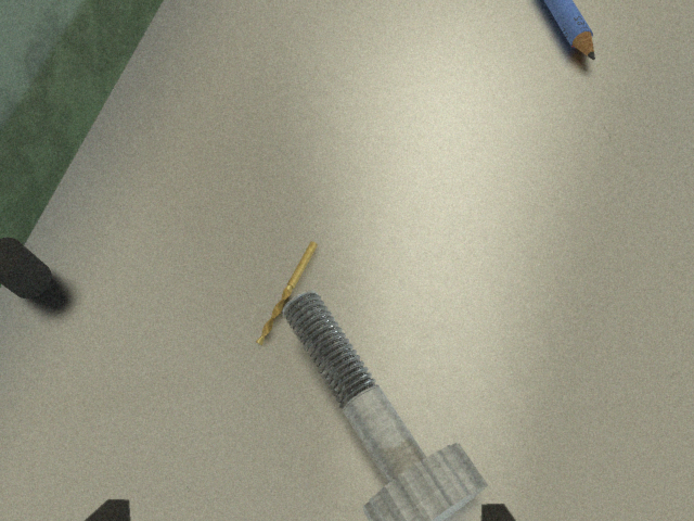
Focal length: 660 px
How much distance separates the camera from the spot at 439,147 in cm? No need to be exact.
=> 30 cm
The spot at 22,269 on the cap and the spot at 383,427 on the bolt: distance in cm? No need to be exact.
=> 16 cm
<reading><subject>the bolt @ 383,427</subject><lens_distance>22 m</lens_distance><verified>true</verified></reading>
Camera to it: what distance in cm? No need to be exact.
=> About 22 cm, going by the photo. Is 22 m a typo?
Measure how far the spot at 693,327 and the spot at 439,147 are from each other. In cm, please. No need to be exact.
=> 13 cm
